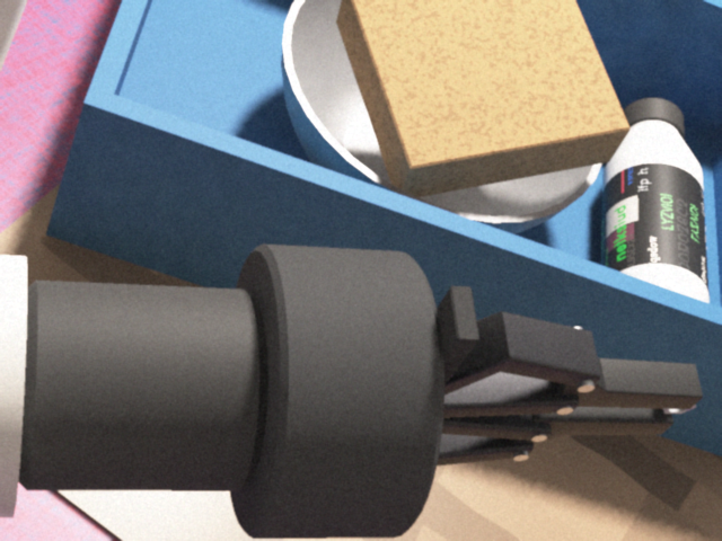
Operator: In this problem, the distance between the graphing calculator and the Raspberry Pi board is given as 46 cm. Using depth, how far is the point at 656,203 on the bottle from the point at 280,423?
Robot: 28.8 cm
